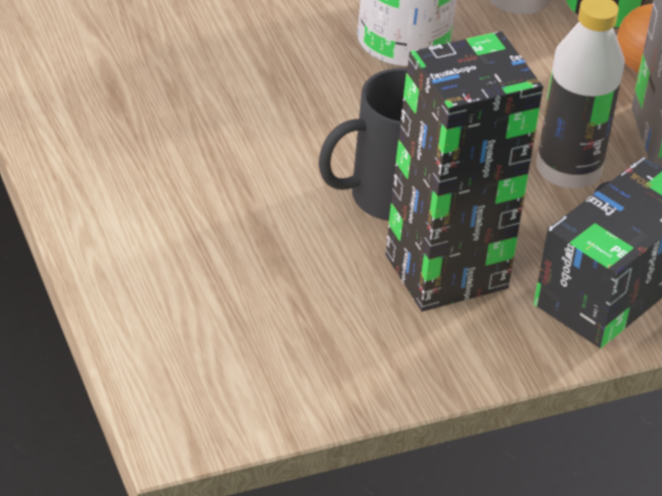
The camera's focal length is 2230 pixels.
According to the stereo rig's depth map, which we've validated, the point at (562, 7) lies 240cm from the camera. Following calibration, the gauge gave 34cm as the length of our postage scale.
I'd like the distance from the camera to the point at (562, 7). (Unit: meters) 2.4 meters.
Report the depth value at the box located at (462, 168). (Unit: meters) The depth is 1.94 meters.
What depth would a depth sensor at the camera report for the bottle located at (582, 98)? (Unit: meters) The camera is 2.11 meters from the bottle located at (582, 98).
